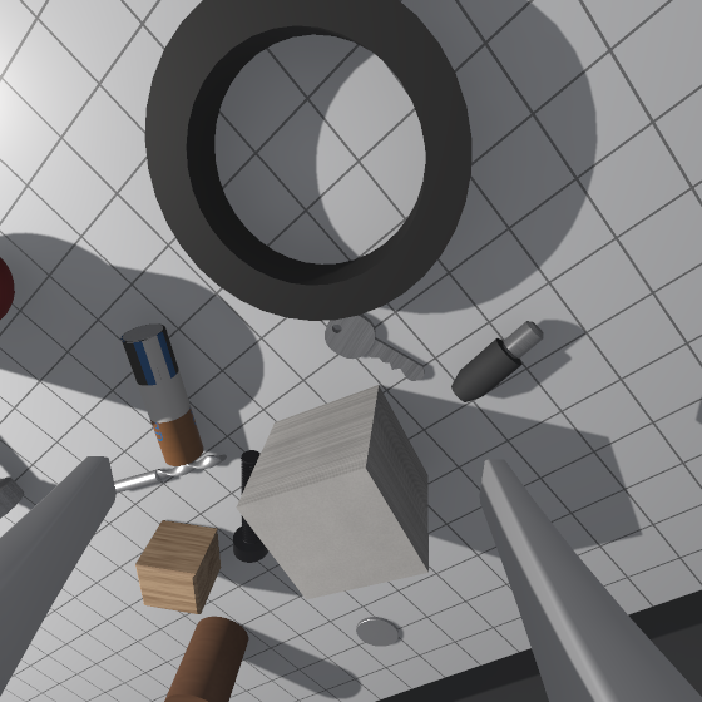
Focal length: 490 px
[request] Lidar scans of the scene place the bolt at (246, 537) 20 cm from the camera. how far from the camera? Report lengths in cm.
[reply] 20
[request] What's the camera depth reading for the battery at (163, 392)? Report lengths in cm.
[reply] 16.9
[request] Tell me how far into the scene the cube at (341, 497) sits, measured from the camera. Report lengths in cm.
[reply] 13.9
